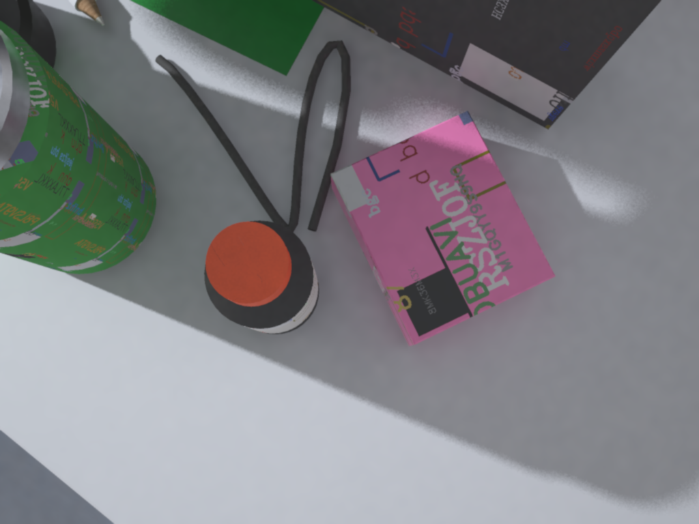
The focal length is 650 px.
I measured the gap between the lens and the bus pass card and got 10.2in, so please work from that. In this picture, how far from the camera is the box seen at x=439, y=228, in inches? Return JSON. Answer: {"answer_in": 12.3}
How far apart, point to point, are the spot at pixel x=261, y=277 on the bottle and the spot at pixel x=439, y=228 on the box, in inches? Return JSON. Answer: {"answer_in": 4.3}
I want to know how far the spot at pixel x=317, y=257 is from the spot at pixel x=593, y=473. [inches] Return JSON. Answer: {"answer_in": 6.9}
